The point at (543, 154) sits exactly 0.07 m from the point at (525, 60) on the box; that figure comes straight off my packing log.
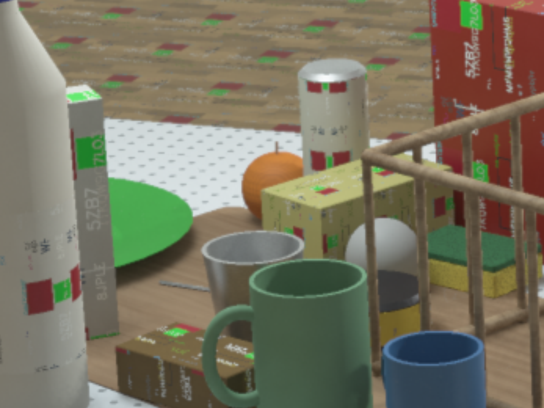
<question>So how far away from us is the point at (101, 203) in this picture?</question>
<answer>2.69 m</answer>
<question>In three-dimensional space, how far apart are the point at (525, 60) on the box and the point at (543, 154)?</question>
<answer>0.07 m</answer>
